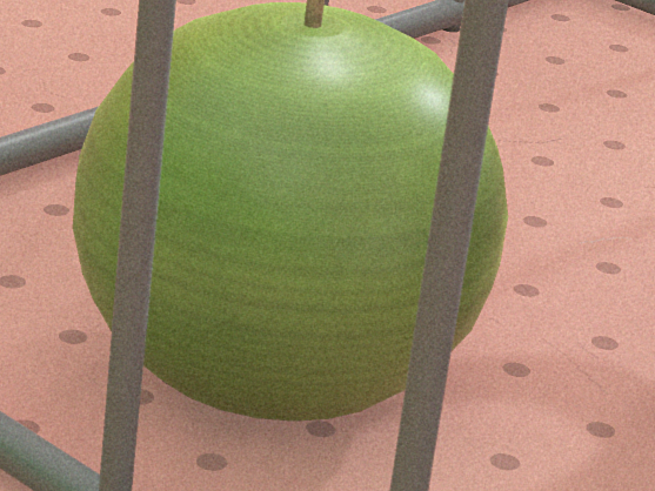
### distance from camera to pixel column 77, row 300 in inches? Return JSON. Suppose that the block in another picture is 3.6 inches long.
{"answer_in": 13}

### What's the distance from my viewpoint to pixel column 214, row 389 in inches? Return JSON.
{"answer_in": 11}

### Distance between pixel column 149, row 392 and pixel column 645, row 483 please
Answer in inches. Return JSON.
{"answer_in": 3}

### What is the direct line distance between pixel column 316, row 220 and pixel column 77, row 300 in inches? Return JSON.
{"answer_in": 3}

